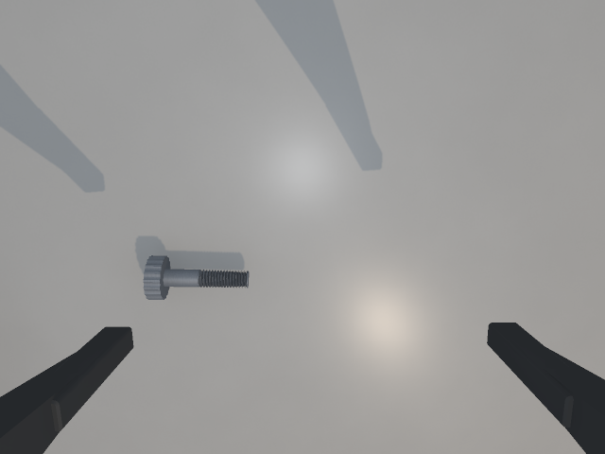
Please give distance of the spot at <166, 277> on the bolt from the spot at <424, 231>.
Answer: Measured point to point, the spot at <166, 277> on the bolt and the spot at <424, 231> are 12 cm apart.
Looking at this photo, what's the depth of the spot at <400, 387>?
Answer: The scene depth at the spot at <400, 387> is 21 cm.
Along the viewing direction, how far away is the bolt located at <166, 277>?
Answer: The distance from the camera to the bolt located at <166, 277> is 17.3 cm.
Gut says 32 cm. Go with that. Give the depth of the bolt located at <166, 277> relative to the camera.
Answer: The depth of the bolt located at <166, 277> is 17.3 cm.
